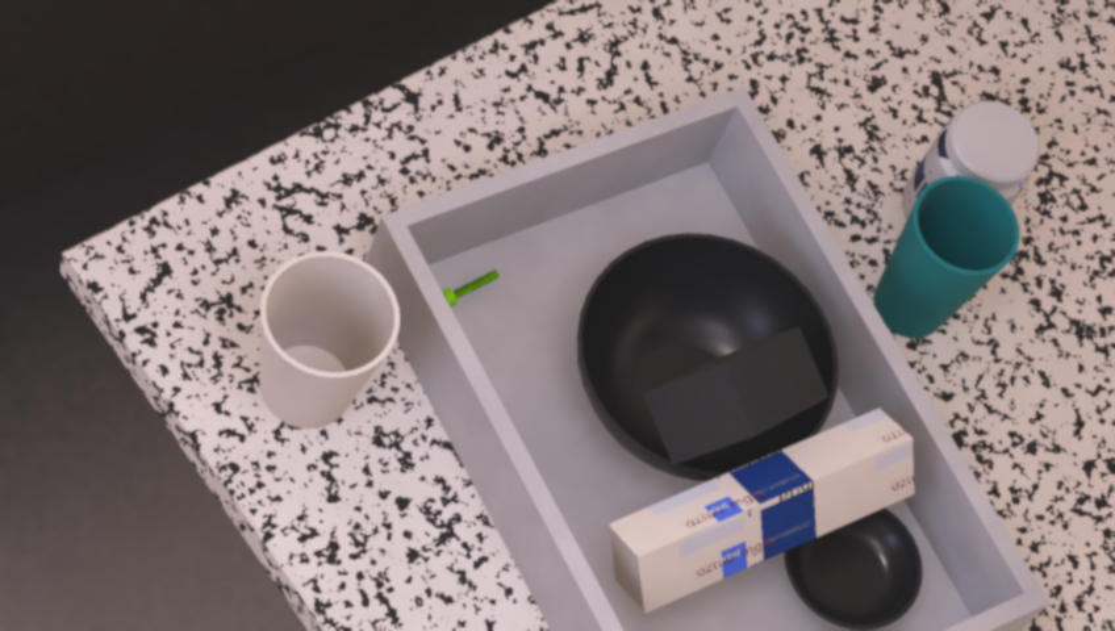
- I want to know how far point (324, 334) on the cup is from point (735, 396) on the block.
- 26 centimetres
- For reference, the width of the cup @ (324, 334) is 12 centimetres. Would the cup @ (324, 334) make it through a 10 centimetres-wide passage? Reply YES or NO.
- NO
